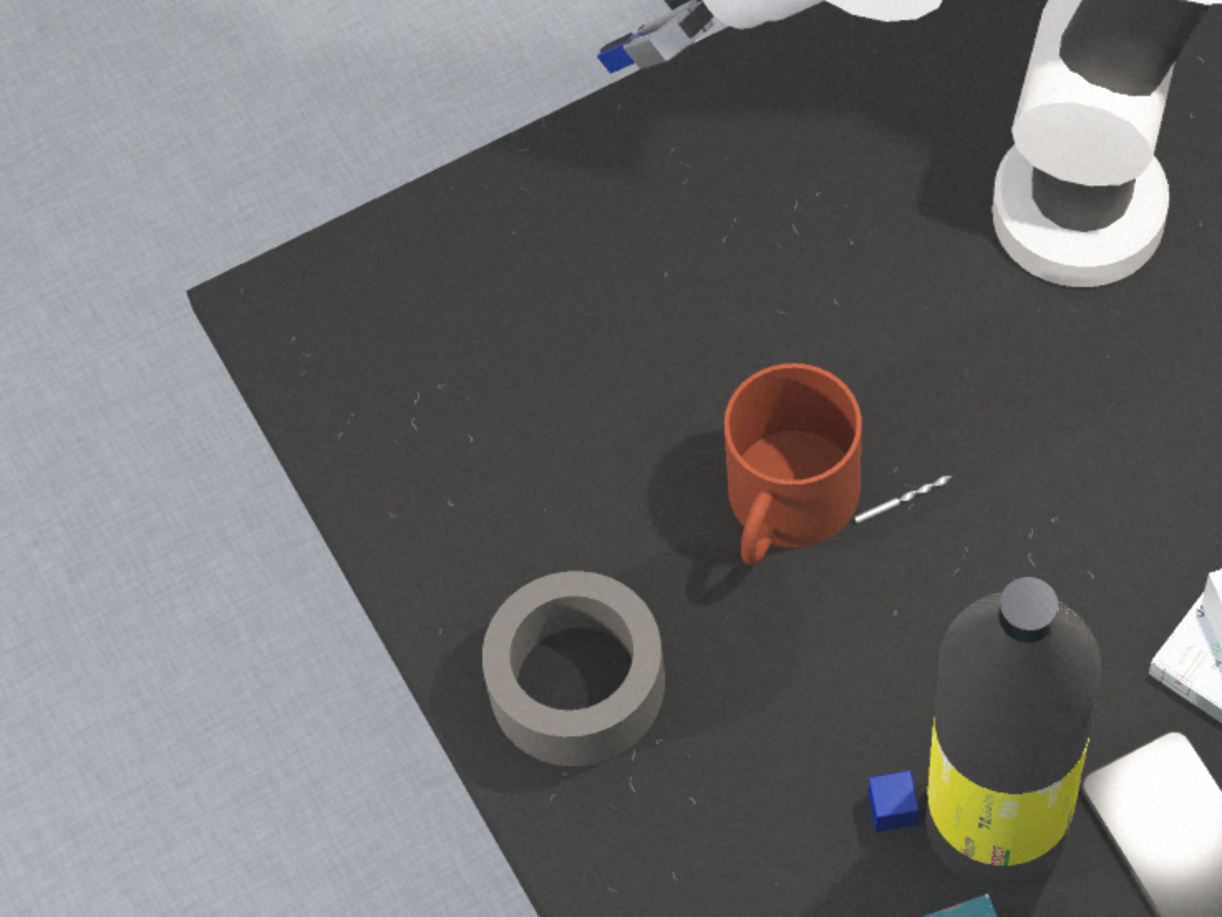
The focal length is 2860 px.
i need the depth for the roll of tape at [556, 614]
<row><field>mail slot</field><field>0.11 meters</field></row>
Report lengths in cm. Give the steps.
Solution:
Actual span ≈ 10.8 cm
Endpoints: (488, 690), (660, 647)
Apparent span = √((660 - 488)² + (690 - 647)²) = 177 px
Distance = focal length · actual span / apparent span = 2860 · 10.8 / 177 = 174.5 cm
